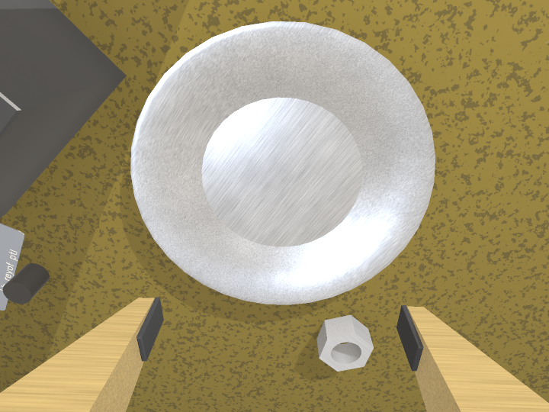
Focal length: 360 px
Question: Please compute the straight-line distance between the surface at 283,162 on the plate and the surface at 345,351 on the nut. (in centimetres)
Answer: The distance is about 17.5 centimeters.

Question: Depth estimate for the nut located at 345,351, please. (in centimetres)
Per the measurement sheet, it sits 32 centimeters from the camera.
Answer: It's 32 centimeters.

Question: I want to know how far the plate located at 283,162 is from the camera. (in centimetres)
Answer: 24.6 centimeters from the camera.

